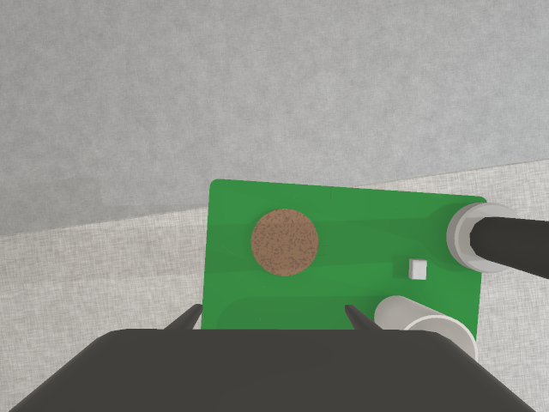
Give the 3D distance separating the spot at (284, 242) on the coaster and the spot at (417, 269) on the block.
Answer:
Roughly 17 centimeters in a straight line.
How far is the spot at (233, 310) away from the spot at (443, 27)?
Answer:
I'd say 146 centimeters.
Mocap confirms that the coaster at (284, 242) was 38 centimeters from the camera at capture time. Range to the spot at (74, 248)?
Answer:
The depth is 39 centimeters.
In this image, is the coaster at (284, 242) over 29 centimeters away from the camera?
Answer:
Yes.
